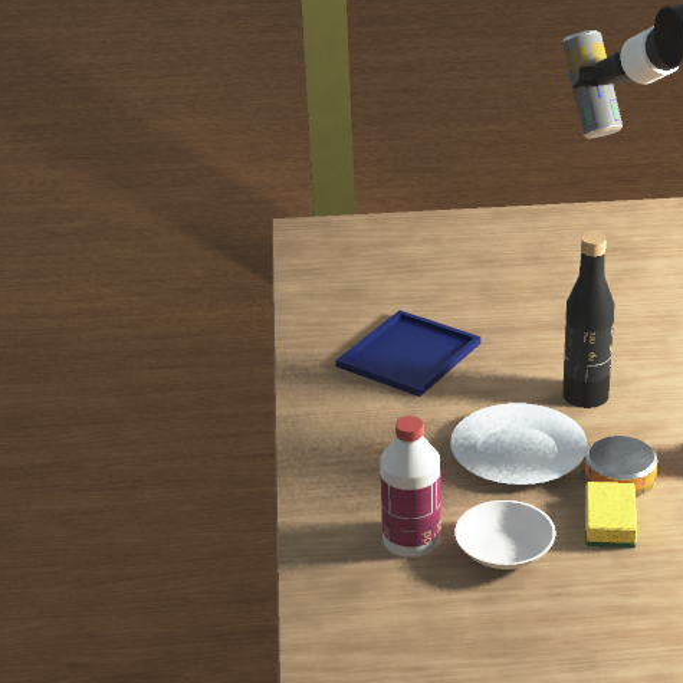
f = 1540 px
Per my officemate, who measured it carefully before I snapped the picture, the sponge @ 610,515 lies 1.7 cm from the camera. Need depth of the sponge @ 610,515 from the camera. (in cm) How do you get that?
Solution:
1.7 cm can't be right, so I'll go by the picture.
Physical size: about 5.5 cm
Edge pixels: (585, 514), (634, 514)
Size in the image = 634 - 585 = 49 px
Distance = focal length * physical size / size in the image = 1540 * 5.5 / 49 = 172.9 cm
